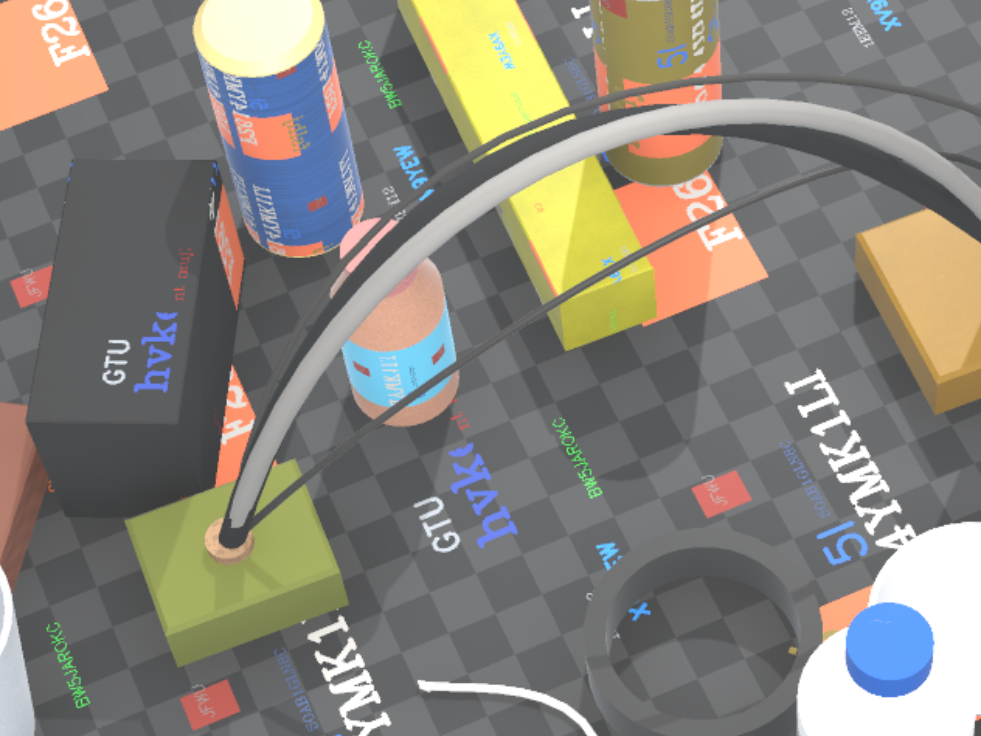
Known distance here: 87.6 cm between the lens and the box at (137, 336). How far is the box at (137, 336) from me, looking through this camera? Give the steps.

Distance from the camera = 87.6 cm (as stated)
So the depth is 87.6 cm.
